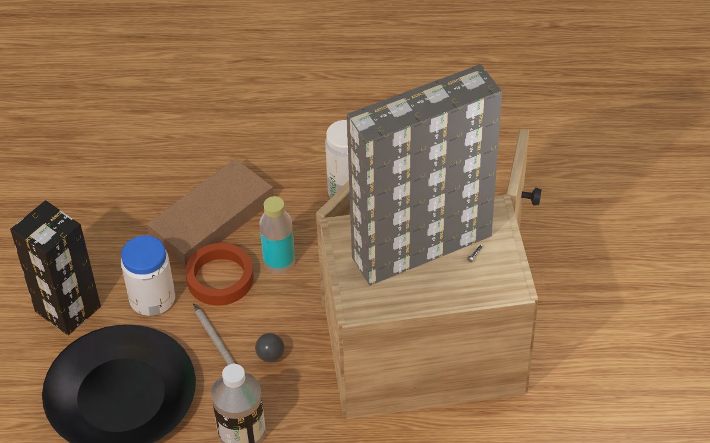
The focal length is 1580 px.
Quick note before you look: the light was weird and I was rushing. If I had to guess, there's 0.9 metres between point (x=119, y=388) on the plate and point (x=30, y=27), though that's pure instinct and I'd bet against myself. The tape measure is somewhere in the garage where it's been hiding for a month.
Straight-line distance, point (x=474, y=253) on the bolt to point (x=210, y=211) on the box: 0.5 metres.
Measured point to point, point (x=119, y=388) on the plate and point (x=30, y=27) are 0.8 metres apart.
